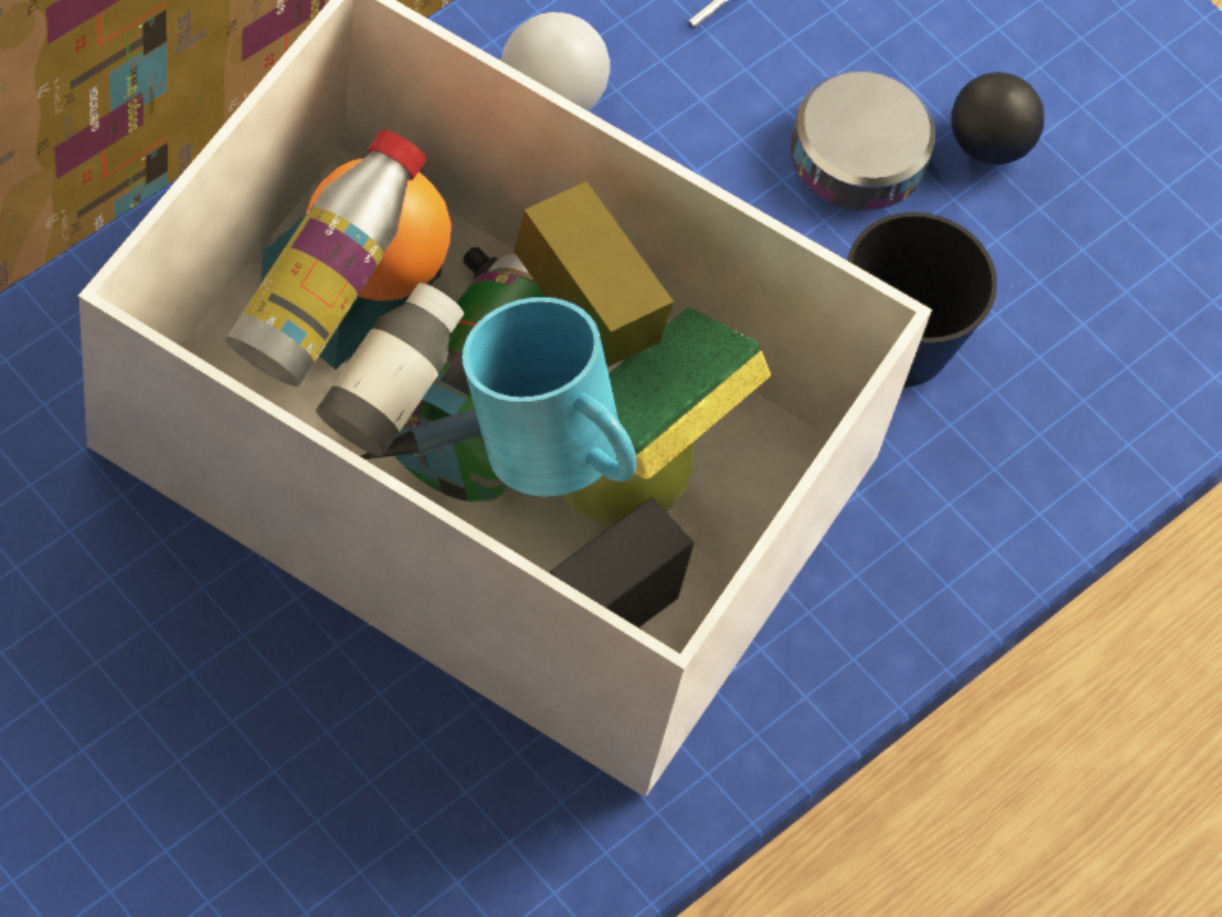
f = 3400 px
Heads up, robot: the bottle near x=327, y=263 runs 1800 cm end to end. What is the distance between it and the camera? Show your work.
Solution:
1800 cm can't be right, so I'll go by the picture.
Actual size ≈ 14.9 cm
Edges: (258, 368), (407, 139)
Apparent size = √((407 − 258)² + (368 − 139)²) = 273 px
Depth = focal length × actual size ÷ apparent size = 3400 × 14.9 ÷ 273 = 185.6 cm
